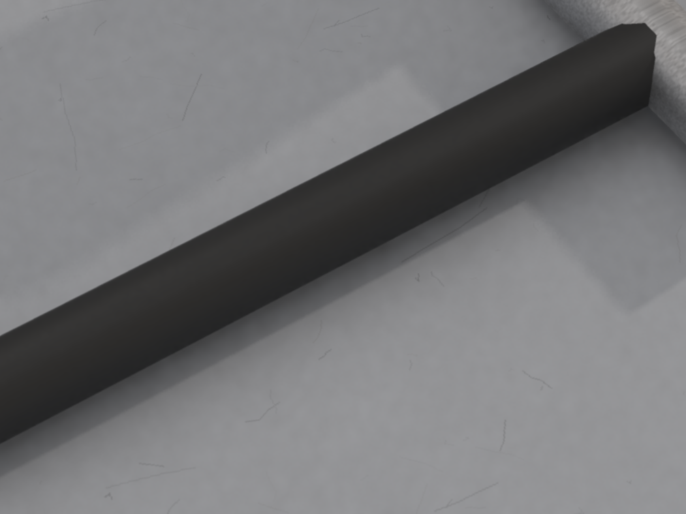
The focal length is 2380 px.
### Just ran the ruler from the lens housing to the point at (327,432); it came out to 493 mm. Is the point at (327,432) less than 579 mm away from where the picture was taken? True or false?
True.

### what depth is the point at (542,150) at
525 mm.

